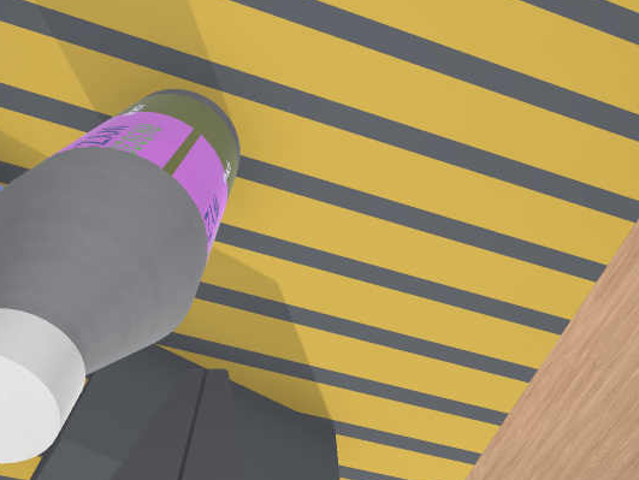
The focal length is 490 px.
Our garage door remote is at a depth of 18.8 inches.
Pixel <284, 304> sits 12.1 inches from the camera.
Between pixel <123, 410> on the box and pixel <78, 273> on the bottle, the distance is 7 inches.
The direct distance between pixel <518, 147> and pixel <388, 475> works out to 10.3 inches.
